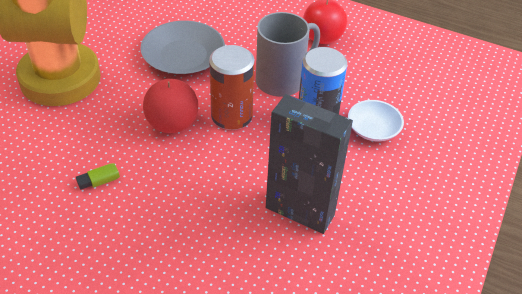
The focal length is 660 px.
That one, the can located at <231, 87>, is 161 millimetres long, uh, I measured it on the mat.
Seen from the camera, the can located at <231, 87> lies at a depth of 1173 millimetres.
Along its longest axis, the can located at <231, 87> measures 161 millimetres.
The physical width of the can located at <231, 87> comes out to 78 millimetres.
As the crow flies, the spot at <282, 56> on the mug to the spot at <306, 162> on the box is 319 millimetres.
